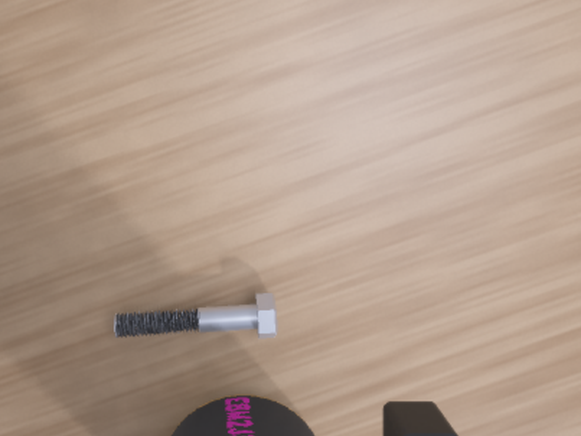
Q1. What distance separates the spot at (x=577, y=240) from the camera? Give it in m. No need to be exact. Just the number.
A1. 0.25

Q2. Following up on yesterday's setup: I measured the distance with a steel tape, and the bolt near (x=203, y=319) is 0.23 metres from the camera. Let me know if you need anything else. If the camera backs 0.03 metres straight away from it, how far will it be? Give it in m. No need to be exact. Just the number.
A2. 0.26

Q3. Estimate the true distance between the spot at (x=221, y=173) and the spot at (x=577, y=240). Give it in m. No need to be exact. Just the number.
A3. 0.12

